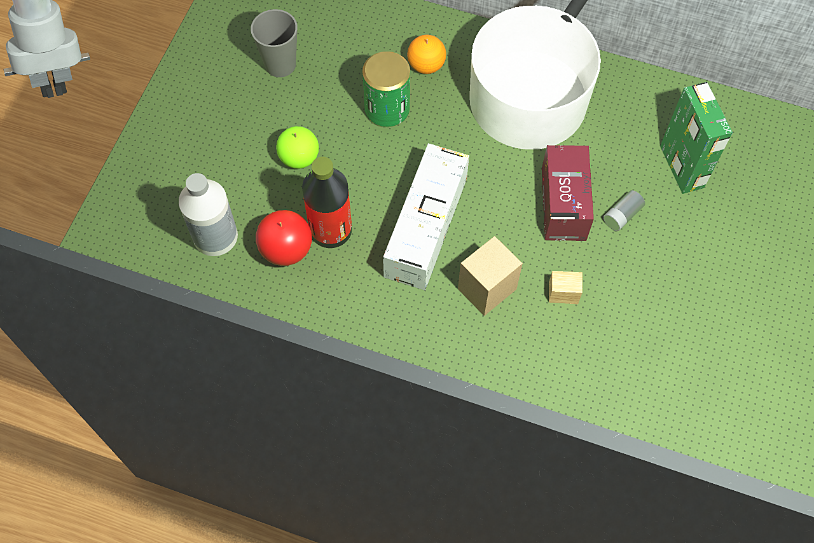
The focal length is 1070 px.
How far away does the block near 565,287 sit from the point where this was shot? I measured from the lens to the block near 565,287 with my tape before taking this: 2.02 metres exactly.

The depth is 2.02 metres.

